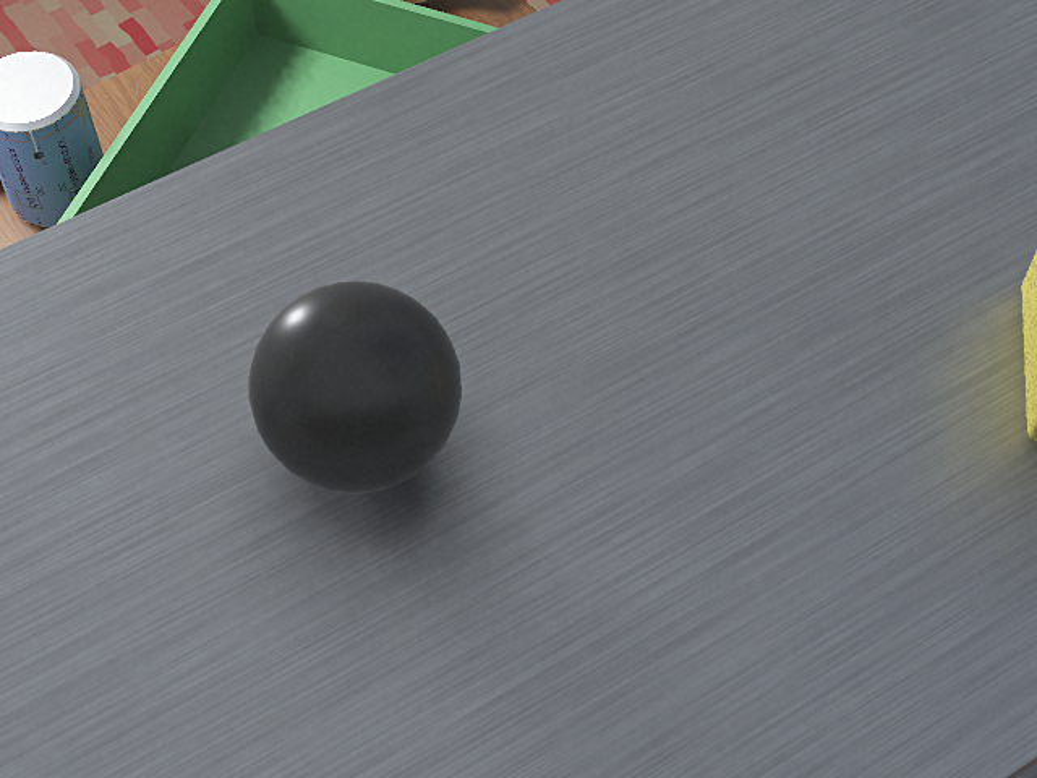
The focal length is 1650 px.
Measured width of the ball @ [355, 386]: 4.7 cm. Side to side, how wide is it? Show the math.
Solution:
True size = 4.7 cm (your figure)
Answer: 4.7 cm
